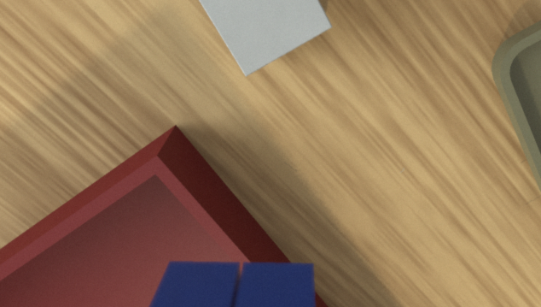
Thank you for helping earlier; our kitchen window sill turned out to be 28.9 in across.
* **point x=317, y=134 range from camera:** 9.5 in.
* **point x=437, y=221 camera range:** 10.1 in.
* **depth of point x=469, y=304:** 10.8 in.
